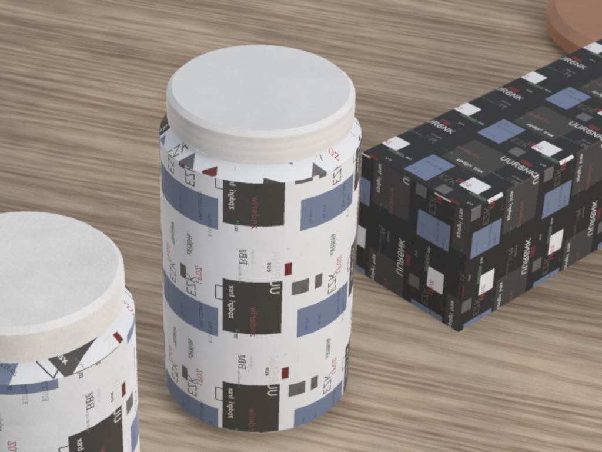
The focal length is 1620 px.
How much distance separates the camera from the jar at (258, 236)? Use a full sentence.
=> Seen from the camera, the jar at (258, 236) lies at a depth of 0.625 metres.
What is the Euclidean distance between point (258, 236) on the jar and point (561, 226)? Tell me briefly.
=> Straight-line distance, point (258, 236) on the jar to point (561, 226): 0.206 metres.
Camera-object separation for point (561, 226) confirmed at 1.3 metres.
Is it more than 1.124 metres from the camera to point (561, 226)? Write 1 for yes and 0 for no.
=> 1
